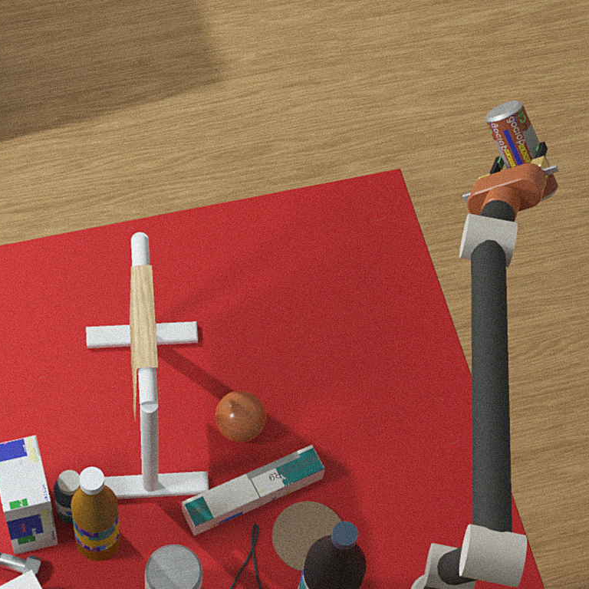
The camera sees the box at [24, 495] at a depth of 2.05 m.
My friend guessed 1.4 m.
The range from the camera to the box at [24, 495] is 2.05 m.
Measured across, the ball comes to 0.07 m.
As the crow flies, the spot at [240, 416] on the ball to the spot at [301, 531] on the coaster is 0.18 m.
